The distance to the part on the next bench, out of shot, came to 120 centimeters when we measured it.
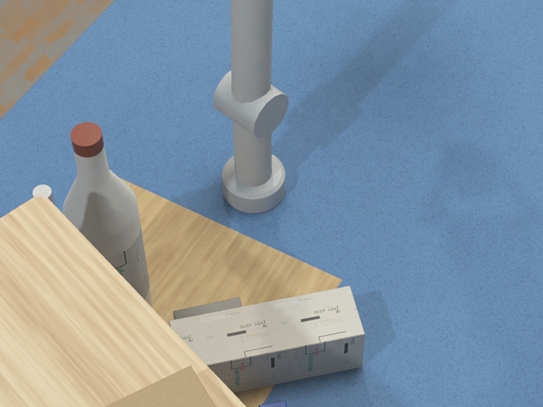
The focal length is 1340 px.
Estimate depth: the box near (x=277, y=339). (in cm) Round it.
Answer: Approximately 140 centimeters.
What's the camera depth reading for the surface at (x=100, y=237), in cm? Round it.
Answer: It's roughly 134 centimeters from the lens.
